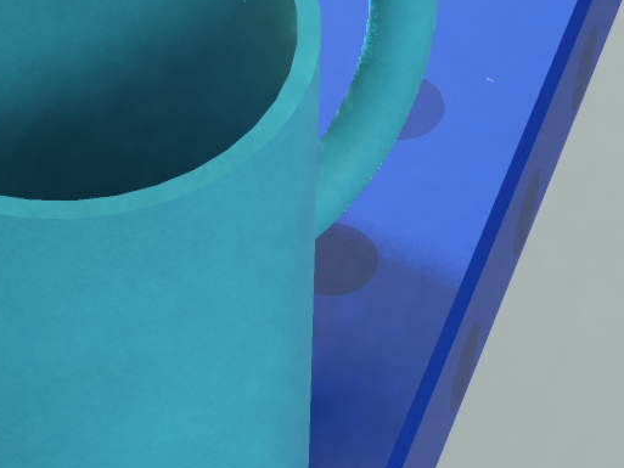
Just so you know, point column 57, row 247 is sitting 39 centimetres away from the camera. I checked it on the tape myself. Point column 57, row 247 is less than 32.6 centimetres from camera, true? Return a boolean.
False
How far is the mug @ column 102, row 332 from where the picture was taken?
40.2 centimetres.
